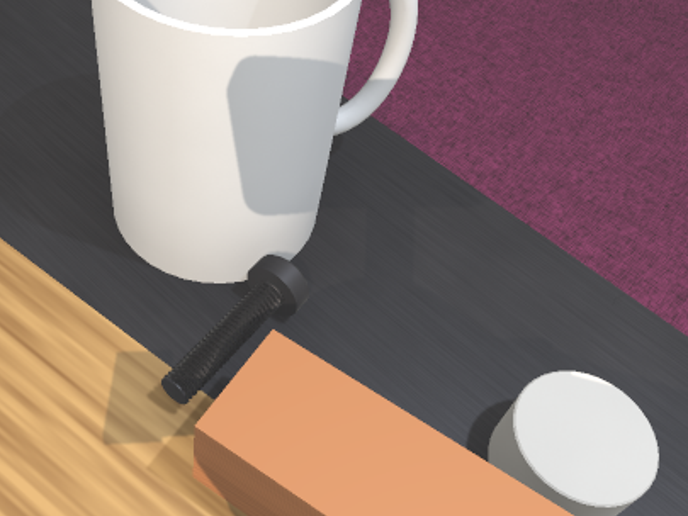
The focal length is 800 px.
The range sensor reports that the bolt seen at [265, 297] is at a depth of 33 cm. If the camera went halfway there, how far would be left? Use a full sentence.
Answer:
That comes to 16.5 cm.
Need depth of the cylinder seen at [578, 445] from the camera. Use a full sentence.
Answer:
The cylinder seen at [578, 445] has a depth from the camera of 30 cm.
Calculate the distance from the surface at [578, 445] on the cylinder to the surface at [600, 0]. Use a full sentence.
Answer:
As the crow flies, the surface at [578, 445] on the cylinder to the surface at [600, 0] is 219.4 cm.
